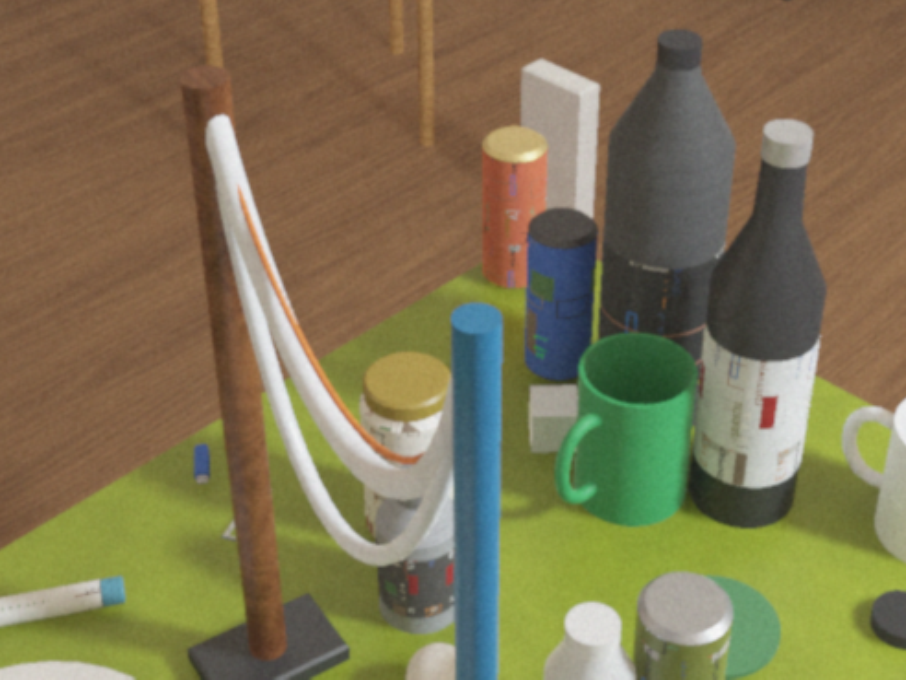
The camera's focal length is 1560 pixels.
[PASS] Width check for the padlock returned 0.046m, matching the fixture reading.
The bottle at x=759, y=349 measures 0.073m across.
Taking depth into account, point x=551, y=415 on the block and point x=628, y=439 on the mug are 0.102m apart.
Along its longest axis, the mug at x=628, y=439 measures 0.134m.
